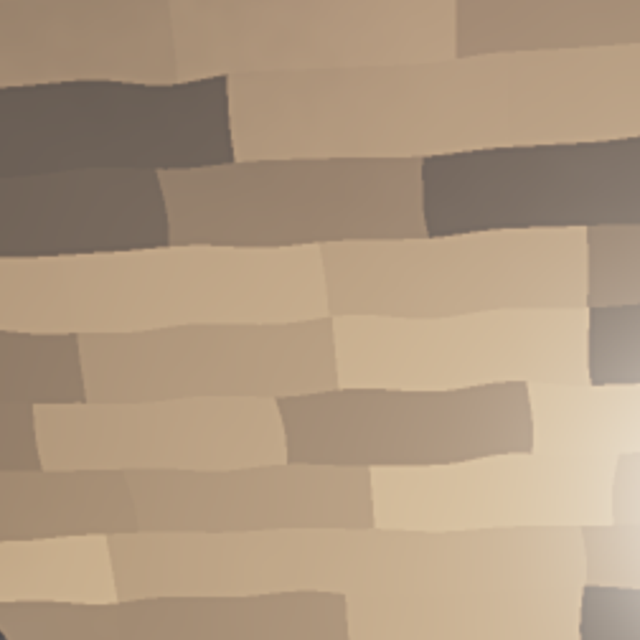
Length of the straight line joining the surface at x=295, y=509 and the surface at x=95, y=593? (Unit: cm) 7.4 cm
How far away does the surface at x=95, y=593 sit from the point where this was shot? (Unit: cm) 28.5 cm
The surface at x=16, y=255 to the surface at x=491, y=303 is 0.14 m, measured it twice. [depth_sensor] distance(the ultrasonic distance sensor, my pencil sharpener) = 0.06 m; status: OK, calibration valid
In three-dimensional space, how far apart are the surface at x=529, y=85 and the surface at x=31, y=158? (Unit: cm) 14.1 cm
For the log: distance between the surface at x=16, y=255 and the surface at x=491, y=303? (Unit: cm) 14 cm
